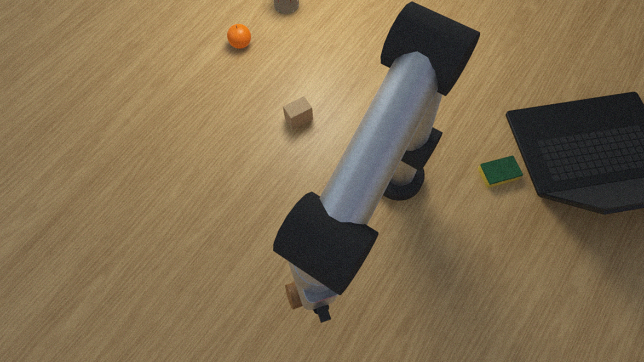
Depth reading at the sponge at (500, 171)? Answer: 105.1 cm.
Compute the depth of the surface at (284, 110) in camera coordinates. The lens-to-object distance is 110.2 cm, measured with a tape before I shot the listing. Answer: 110.2 cm.
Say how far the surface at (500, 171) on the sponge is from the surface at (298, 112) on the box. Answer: 50.4 cm.
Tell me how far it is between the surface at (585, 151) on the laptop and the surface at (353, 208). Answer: 83.1 cm.
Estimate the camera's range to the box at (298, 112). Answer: 109.6 cm.
